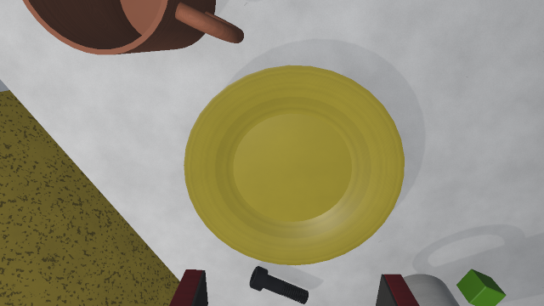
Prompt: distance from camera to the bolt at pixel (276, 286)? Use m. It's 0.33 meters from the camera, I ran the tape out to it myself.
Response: 0.33 meters

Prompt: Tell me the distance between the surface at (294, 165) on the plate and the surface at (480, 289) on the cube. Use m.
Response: About 0.24 meters

